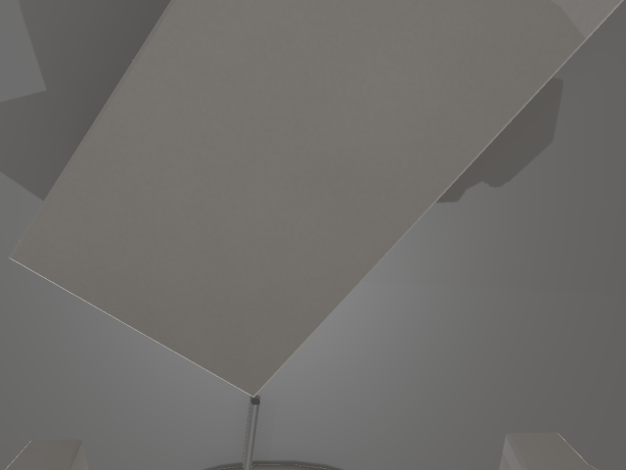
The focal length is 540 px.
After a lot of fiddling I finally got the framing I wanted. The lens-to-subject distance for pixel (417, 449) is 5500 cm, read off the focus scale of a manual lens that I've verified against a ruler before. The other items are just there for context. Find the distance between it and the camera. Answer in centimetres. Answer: It looks closer to 20.2 cm, so I'd double-check that 5500 cm.
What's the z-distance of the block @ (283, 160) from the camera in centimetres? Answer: 9.5 cm
